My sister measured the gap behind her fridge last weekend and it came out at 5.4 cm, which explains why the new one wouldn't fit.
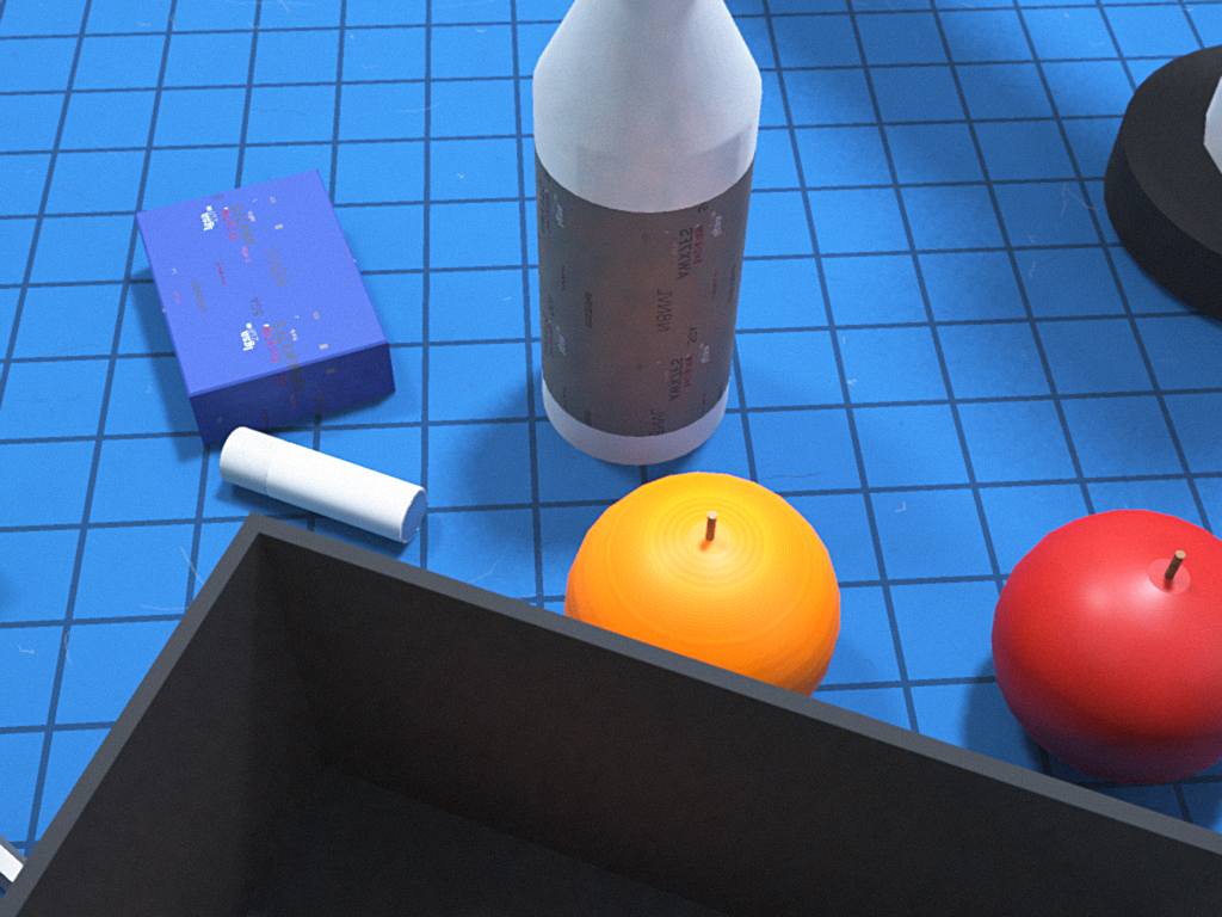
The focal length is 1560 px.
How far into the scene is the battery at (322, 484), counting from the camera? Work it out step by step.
True span ≈ 6.7 cm
Edge pixels: (222, 450), (421, 518)
Span in the image = √((421 - 222)² + (518 - 450)²) = 210 px
Depth = focal length · true span / span in the image = 1560 · 6.7 / 210 = 49.8 cm
